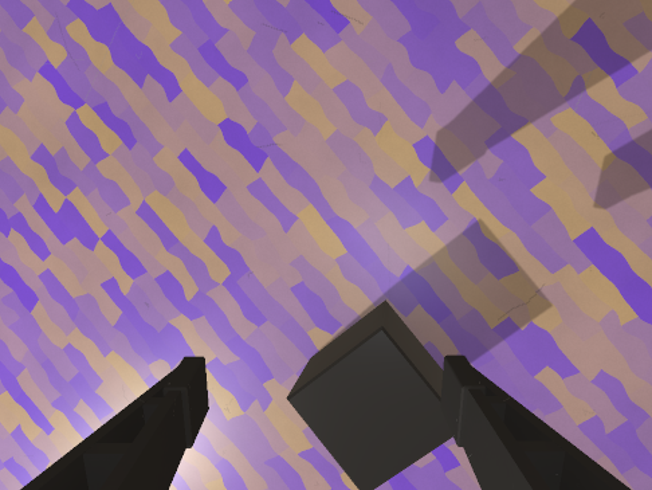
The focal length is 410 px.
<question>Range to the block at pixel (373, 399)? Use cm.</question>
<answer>Approx. 15.8 centimetres</answer>
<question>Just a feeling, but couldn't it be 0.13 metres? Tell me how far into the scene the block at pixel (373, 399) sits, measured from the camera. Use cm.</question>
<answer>Approx. 15.8 centimetres</answer>
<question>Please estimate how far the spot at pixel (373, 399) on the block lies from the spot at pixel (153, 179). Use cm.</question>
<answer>Approx. 15.7 centimetres</answer>
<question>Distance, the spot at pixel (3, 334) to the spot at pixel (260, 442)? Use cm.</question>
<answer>Approx. 16.5 centimetres</answer>
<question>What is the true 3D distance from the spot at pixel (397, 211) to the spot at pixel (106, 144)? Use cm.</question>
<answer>Approx. 15.9 centimetres</answer>
